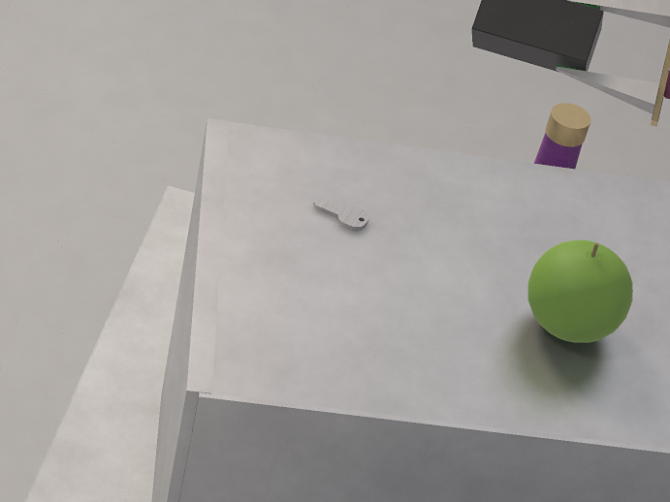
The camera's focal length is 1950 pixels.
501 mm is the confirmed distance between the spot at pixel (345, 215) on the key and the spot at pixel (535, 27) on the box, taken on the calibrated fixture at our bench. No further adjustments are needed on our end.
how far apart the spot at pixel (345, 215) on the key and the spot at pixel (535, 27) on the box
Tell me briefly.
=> It comes to 501 mm.
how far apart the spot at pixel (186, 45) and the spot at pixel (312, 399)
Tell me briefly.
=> Straight line: 2412 mm.
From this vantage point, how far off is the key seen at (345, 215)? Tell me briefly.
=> That's 1466 mm.
